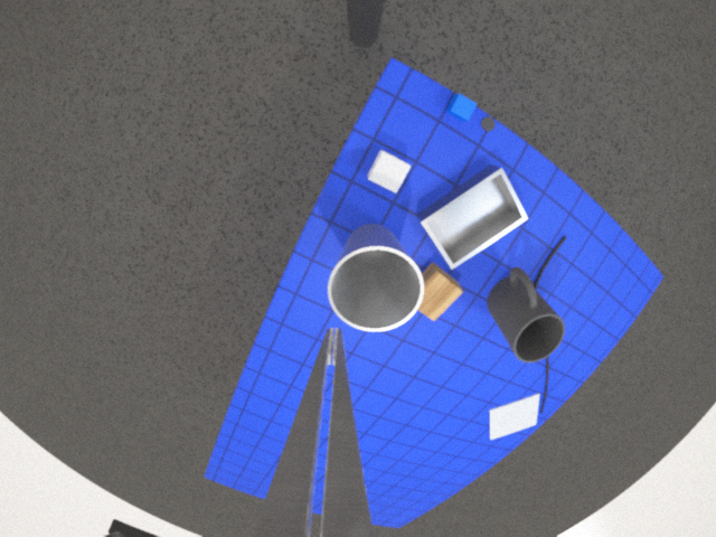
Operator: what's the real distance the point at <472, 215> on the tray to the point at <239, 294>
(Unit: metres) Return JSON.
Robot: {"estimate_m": 1.099}
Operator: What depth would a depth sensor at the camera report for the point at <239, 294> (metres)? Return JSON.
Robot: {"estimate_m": 1.269}
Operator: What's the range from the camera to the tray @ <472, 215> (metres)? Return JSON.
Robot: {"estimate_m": 0.38}
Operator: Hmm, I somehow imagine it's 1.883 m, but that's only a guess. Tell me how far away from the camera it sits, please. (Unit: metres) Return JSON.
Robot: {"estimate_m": 0.38}
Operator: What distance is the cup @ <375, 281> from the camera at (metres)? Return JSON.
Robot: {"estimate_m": 0.387}
